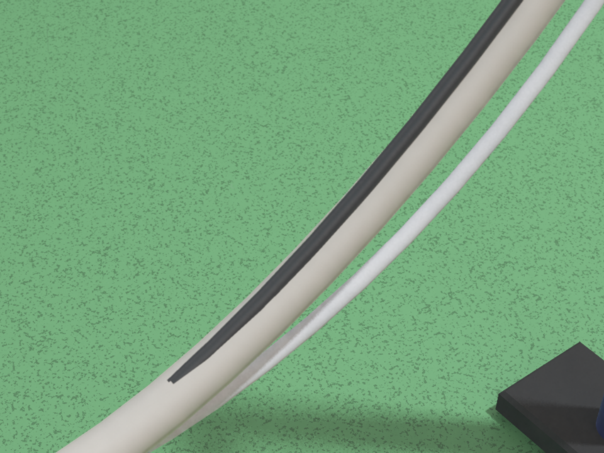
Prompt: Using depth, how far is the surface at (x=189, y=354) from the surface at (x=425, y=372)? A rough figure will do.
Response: about 29 centimetres

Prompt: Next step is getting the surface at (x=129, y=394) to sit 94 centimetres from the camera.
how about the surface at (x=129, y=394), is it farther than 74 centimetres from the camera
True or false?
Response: false

